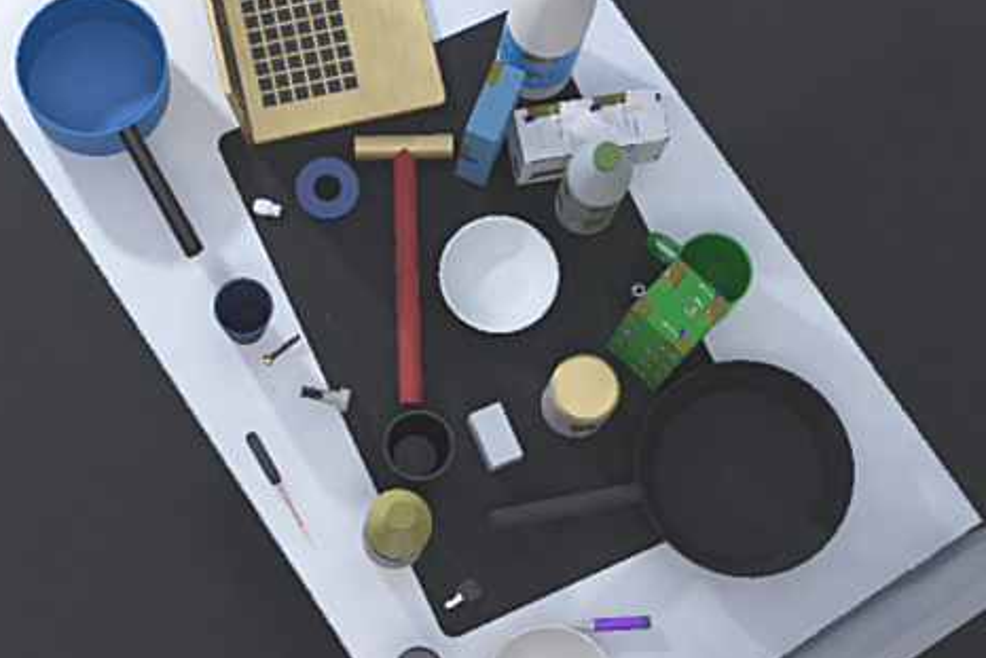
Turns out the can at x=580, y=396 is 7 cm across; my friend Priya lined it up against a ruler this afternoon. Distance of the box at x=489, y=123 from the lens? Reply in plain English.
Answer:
Measured from the camera, the box at x=489, y=123 is 254 cm away.
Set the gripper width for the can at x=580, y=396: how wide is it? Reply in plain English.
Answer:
The physical width of the can at x=580, y=396 comes out to 7 cm.
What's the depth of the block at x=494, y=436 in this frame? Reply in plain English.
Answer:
The camera is separated from the block at x=494, y=436 by 261 cm.
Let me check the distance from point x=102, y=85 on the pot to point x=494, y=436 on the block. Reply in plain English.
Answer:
The 3D distance between point x=102, y=85 on the pot and point x=494, y=436 on the block comes to 61 cm.
